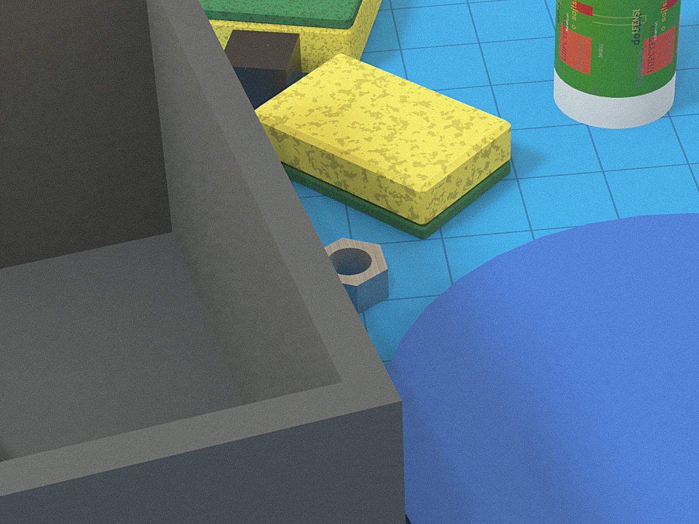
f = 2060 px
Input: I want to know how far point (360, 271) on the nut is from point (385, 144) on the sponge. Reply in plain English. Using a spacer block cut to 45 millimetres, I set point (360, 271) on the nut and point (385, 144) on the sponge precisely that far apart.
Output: 45 millimetres
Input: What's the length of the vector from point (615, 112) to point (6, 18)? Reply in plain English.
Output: Straight line: 205 millimetres.
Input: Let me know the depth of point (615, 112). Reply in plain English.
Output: That's 665 millimetres.
